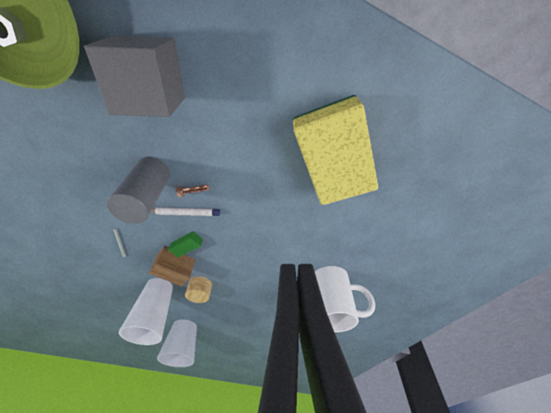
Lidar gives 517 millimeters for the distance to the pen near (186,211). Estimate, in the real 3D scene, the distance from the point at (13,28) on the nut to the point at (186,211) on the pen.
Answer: 328 millimeters
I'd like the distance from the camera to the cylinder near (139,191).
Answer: 387 millimeters
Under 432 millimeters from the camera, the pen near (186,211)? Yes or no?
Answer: no
